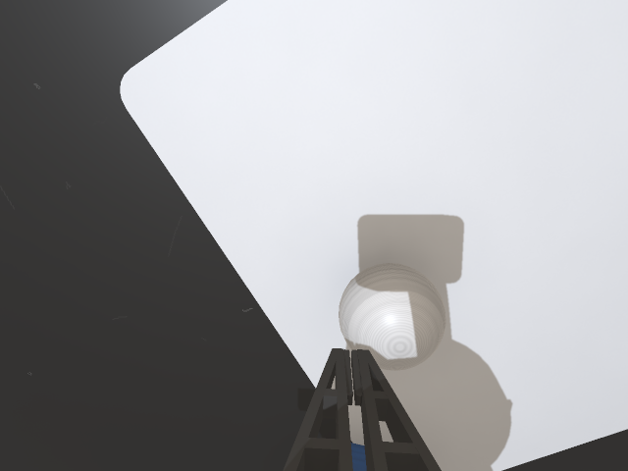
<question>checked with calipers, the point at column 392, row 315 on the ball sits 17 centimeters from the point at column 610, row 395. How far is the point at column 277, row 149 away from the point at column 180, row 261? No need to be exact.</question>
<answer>About 8 centimeters</answer>
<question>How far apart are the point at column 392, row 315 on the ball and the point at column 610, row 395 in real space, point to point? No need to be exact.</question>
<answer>17 centimeters</answer>
